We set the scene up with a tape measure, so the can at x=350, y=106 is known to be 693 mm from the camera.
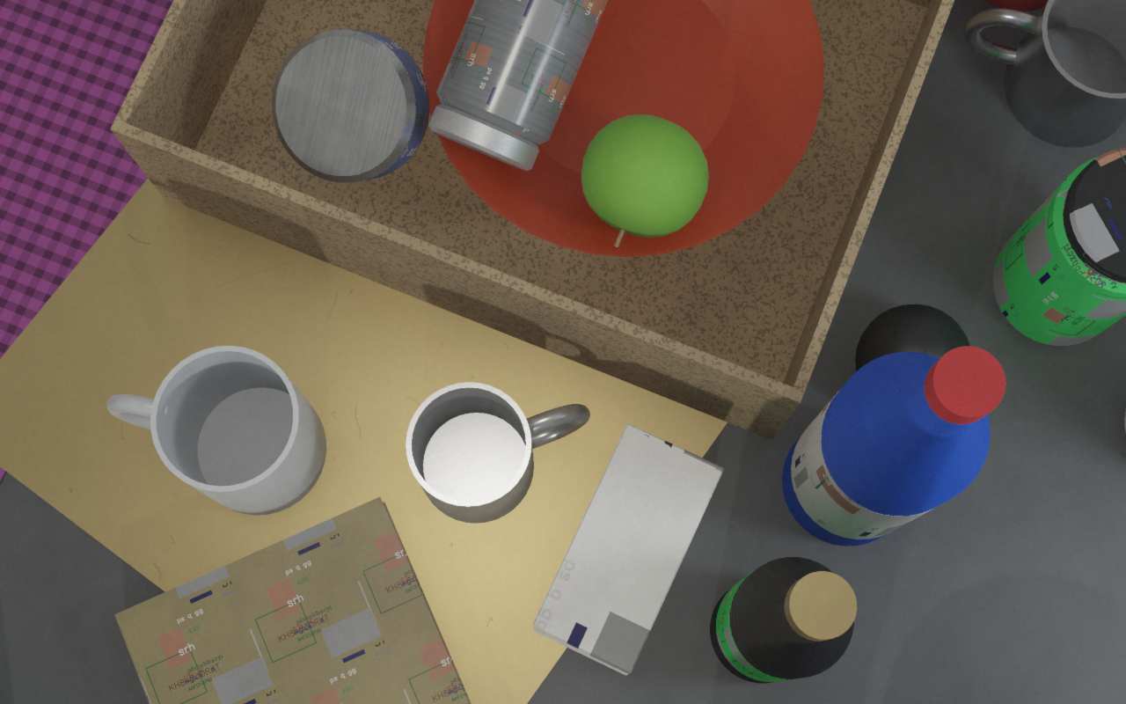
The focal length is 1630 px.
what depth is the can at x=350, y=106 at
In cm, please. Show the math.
Depth ≈ 69.3 cm (your figure)
Answer: 69.3 cm
